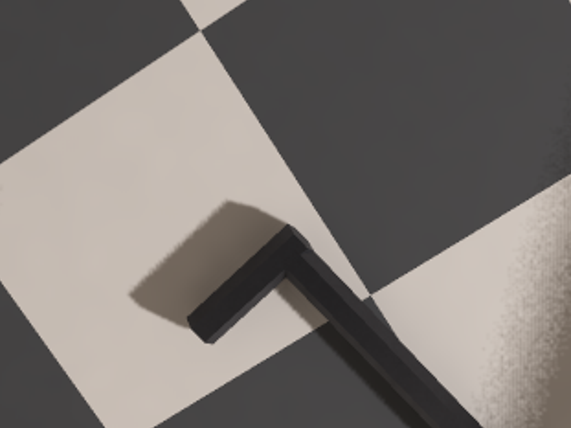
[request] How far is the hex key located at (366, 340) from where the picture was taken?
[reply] 0.164 meters.
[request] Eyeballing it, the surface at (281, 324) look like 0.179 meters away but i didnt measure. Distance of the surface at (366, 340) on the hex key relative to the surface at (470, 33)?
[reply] 0.055 meters.
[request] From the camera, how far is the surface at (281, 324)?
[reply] 0.17 meters.
